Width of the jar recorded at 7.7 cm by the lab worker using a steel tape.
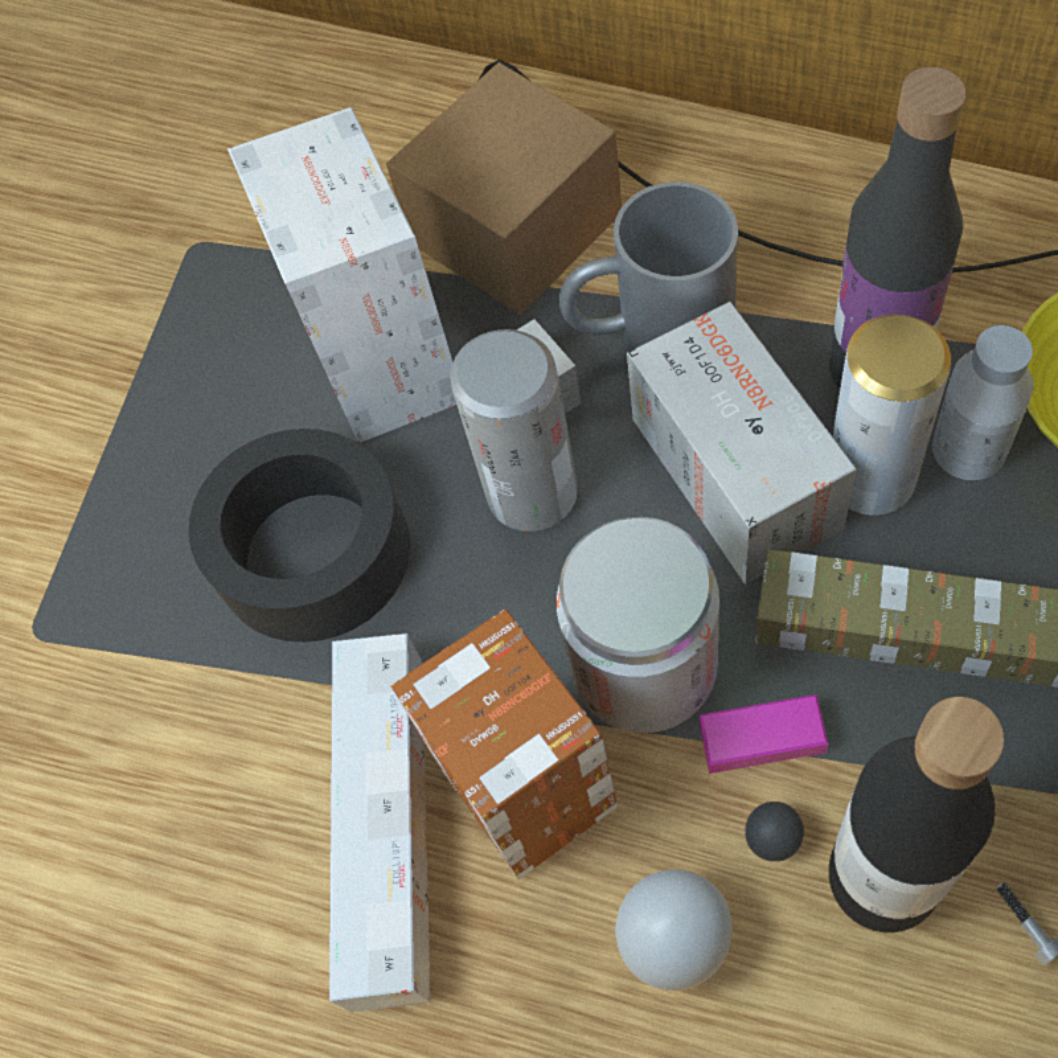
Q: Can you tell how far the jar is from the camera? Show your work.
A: Real size: about 7.7 cm (your figure)
Opposite edges: (560, 624), (718, 624)
Apparent size = 718 - 560 = 158 px
Focal length: about 1340 px
Depth = focal length * real size / apparent size = 1340 * 7.7 / 158 = 65.3 cm
